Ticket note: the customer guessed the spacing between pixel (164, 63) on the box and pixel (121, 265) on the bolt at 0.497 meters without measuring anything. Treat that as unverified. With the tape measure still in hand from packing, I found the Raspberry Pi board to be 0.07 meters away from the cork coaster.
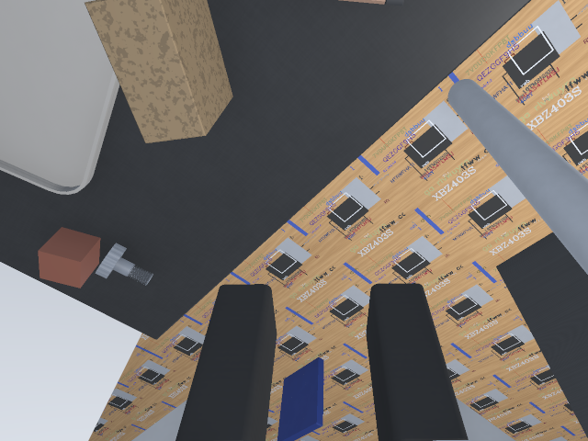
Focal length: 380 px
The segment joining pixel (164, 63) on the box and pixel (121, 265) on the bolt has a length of 0.267 meters.
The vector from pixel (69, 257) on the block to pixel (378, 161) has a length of 0.992 meters.
